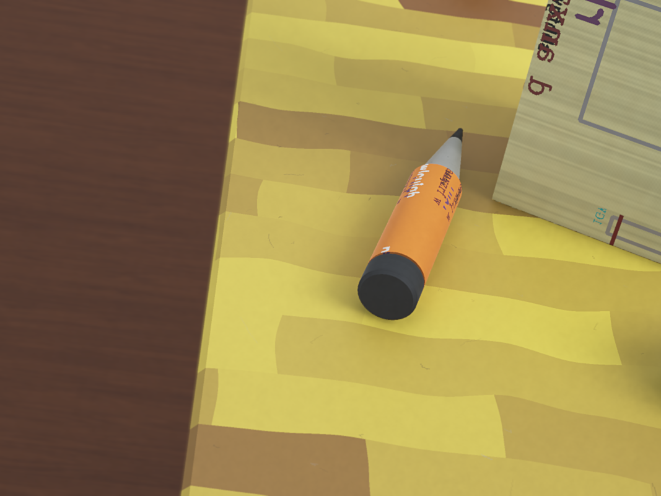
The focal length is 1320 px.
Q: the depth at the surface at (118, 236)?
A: Approximately 183 cm.
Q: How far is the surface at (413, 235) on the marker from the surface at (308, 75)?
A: I'd say 12 cm.
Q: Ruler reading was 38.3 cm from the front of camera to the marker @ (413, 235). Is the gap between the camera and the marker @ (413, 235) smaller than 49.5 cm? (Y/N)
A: Y
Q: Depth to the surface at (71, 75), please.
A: Depth: 214.2 cm.
